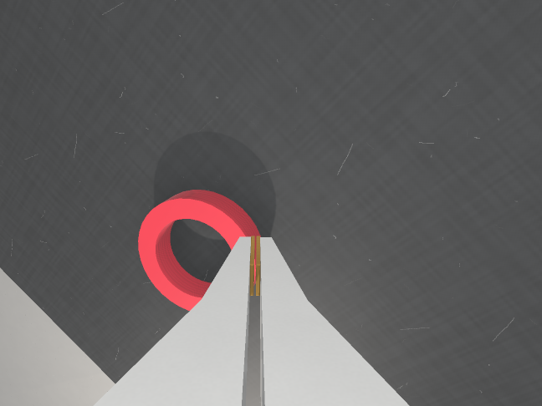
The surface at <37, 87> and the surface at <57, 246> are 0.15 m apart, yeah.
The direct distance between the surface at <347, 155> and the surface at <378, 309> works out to 0.118 m.
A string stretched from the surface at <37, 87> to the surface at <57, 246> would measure 0.15 m.
